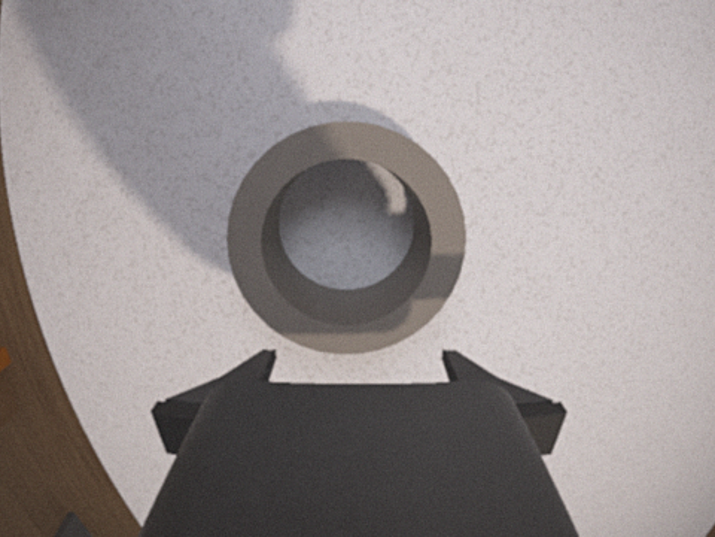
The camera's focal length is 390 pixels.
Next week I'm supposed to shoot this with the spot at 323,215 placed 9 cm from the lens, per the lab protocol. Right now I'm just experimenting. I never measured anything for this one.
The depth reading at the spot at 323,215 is 21 cm.
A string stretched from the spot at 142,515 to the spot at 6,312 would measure 150 cm.
